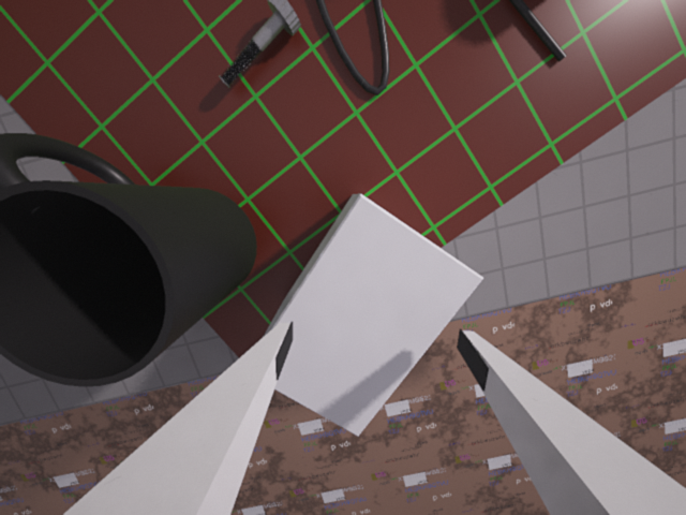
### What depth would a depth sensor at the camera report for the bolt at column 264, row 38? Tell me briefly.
The camera sees the bolt at column 264, row 38 at a depth of 0.159 m.

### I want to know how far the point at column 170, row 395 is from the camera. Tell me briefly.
The point at column 170, row 395 is at a depth of 1.003 m.

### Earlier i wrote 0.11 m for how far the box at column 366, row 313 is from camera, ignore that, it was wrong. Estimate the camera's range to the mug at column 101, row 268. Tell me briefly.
The mug at column 101, row 268 has a depth from the camera of 0.155 m.

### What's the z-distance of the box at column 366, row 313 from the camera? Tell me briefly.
The distance between the lens and the box at column 366, row 313 is 0.116 m.

